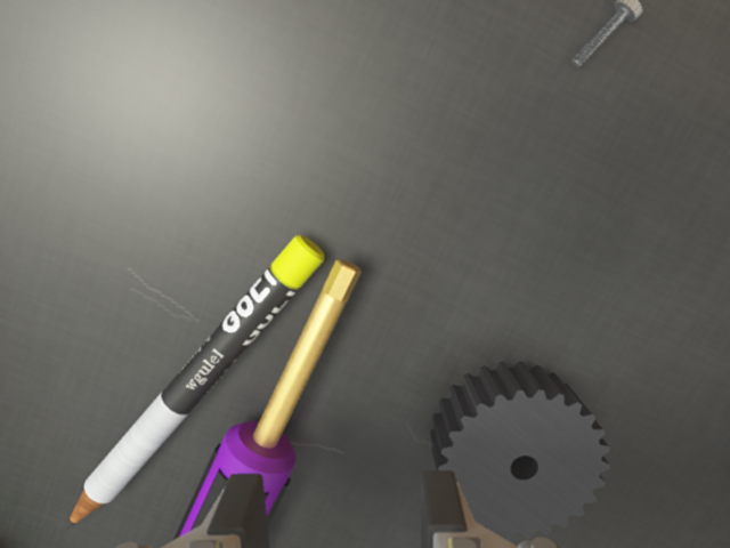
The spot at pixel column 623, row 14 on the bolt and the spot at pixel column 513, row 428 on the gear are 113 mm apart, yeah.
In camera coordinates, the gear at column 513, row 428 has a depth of 147 mm.
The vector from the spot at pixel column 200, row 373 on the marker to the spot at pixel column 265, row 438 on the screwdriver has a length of 27 mm.
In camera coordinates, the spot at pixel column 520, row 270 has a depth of 155 mm.
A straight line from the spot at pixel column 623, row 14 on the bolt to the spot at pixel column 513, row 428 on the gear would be 113 mm long.
